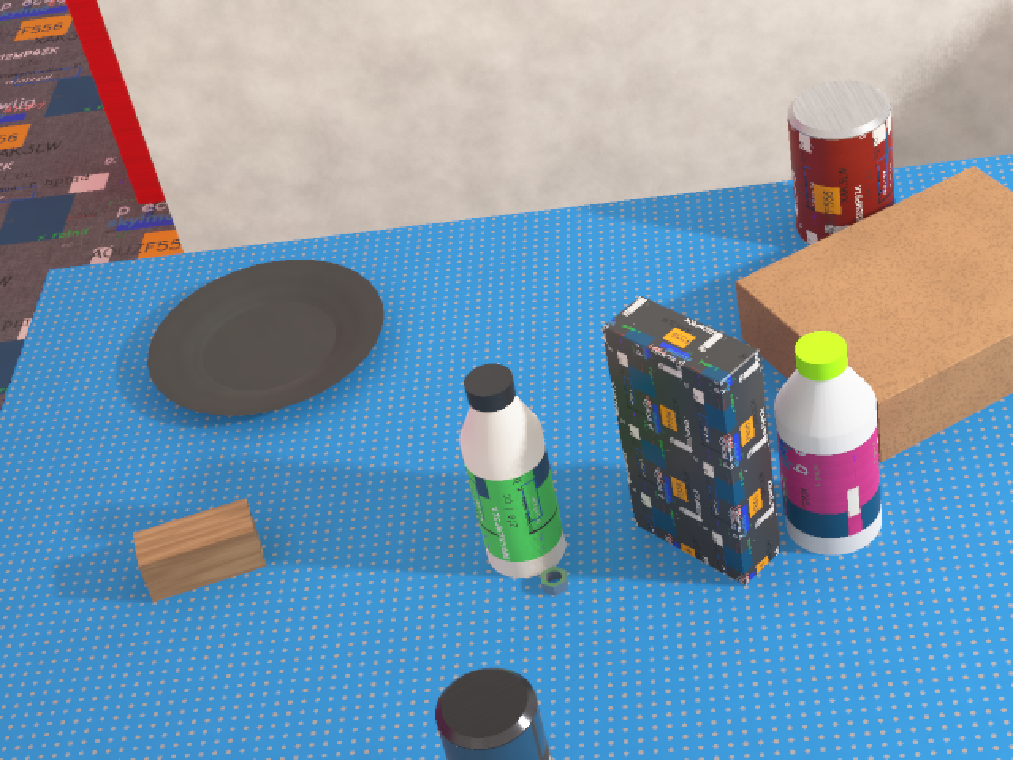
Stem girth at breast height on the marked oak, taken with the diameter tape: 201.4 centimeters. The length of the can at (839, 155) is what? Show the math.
Depth ≈ 137.8 cm
Endpoints: (837, 80), (846, 227)
Size in pixels = √((846 - 837)² + (227 - 80)²) = 147 px
Focal length ≈ 1880 px
Actual size = depth × size in pixels / focal length = 137.8 × 147 / 1880 = 10.8 cm
